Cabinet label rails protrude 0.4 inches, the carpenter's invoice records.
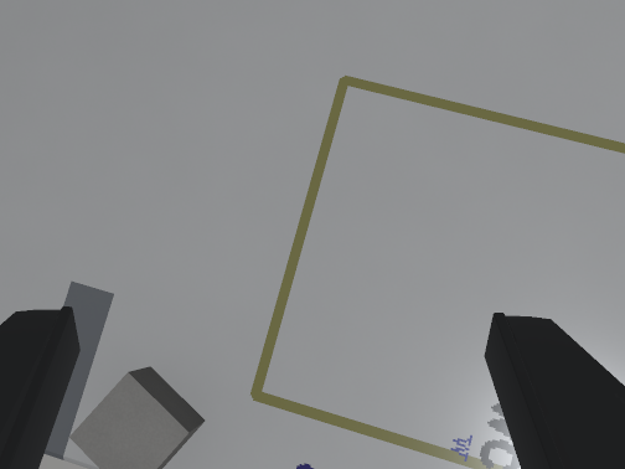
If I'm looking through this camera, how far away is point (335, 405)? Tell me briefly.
10 inches or so.
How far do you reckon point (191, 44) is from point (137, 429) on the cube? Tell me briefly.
approx 5.6 inches
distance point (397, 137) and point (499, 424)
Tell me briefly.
Straight line: 4.2 inches.
